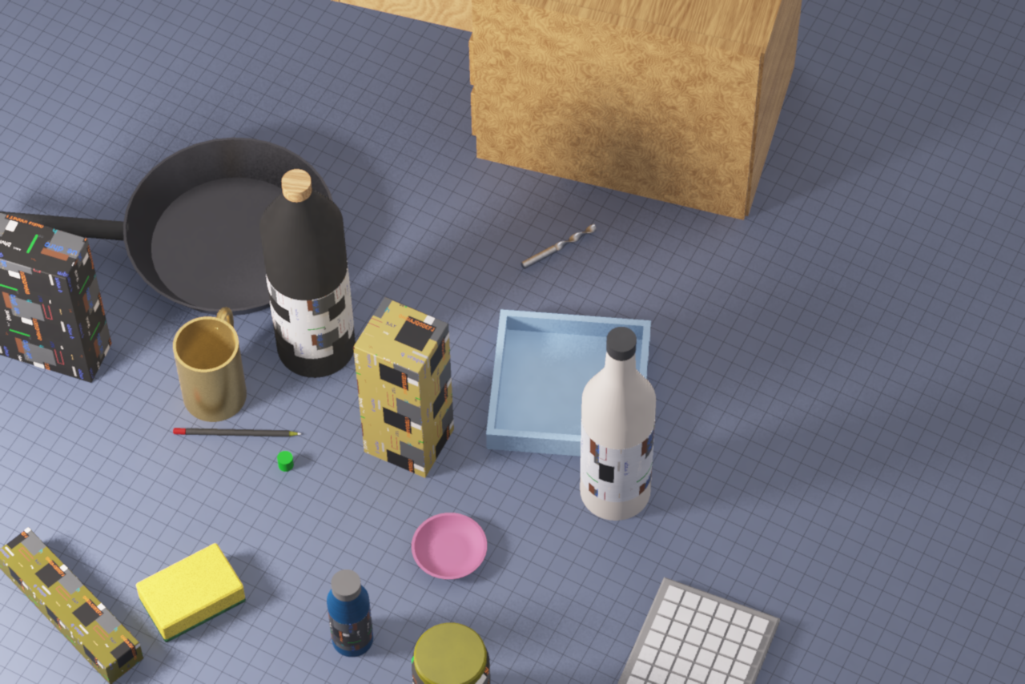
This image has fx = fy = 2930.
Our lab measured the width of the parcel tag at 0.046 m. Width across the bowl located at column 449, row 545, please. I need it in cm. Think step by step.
Distance ≈ 312.0 cm
Opposite edges: (412, 545), (486, 545)
Size in the image = 486 − 412 = 74 px
Actual size = distance × size in the image ÷ focal length = 312.0 × 74 ÷ 2930 = 7.9 cm
